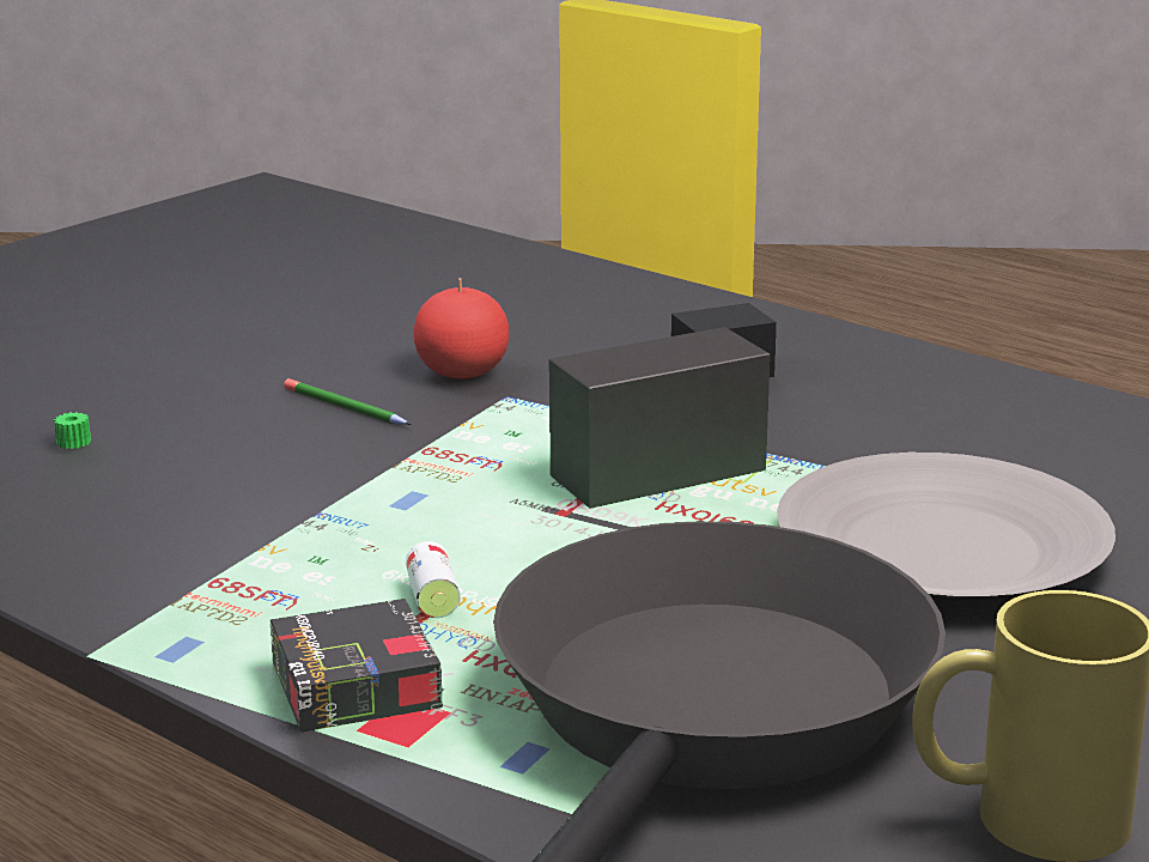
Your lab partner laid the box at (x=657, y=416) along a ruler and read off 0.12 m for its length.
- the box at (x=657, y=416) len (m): 0.12
